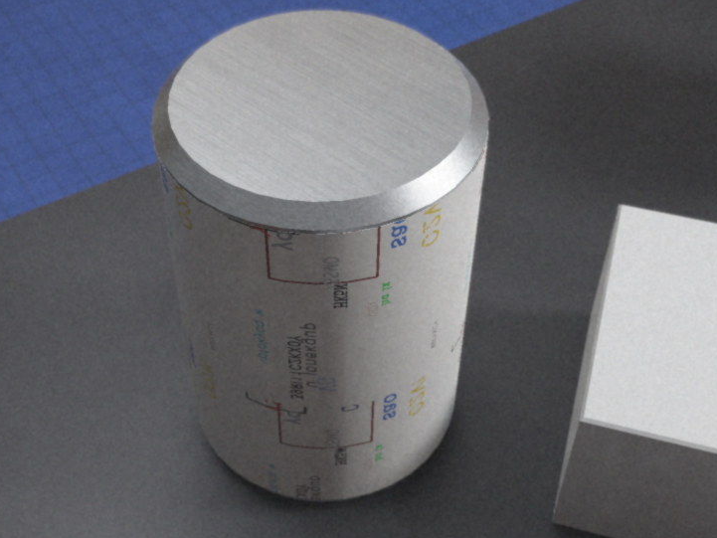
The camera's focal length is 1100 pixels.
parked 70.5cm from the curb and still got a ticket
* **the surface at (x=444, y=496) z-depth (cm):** 29.8
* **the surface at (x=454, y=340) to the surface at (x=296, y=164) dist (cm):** 7.4
